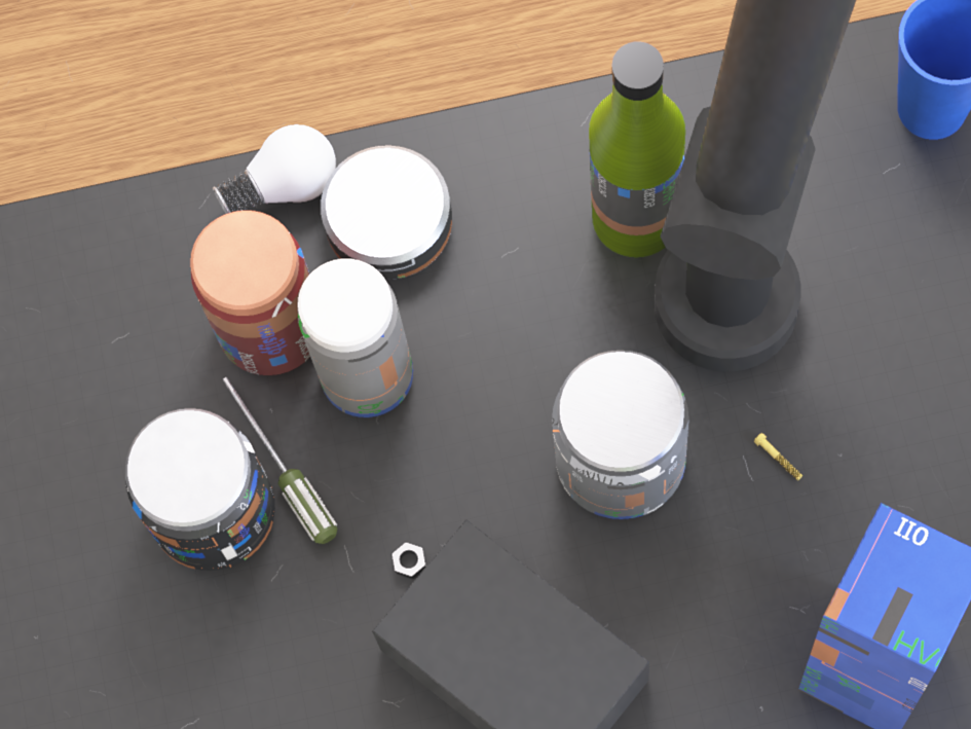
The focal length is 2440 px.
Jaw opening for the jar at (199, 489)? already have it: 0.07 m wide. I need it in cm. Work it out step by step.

Physical size ≈ 7.0 cm (as stated)
Answer: 7.0 cm
